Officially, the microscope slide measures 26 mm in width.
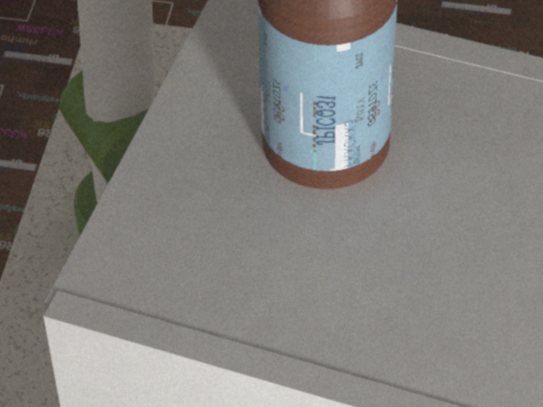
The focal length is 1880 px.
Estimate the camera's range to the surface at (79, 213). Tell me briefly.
The surface at (79, 213) sits about 1667 mm away.
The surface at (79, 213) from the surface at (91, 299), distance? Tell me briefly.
725 mm
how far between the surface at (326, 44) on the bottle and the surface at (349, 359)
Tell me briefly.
Estimated: 154 mm.
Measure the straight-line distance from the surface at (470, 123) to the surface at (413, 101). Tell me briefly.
Close to 34 mm.
